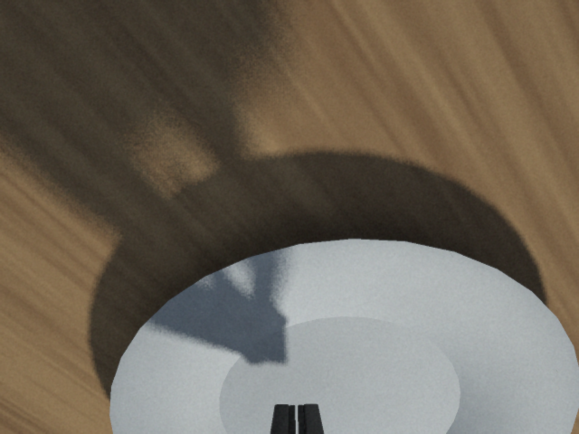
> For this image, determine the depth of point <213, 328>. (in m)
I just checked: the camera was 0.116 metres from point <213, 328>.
0.116 metres
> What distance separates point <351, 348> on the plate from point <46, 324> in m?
0.097 metres
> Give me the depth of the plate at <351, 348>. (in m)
0.129 metres
